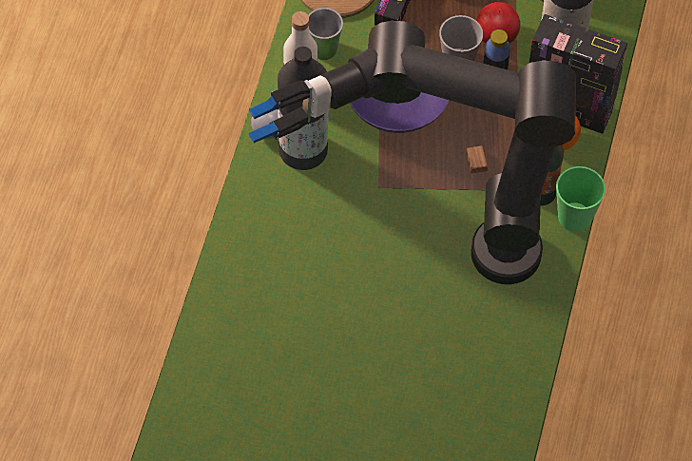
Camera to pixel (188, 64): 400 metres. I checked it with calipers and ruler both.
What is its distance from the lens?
About 5.36 metres, going by the photo. Is 400 metres a typo?
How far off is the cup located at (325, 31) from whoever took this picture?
Depth: 4.35 metres.
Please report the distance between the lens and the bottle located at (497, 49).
Looks like 4.24 metres.
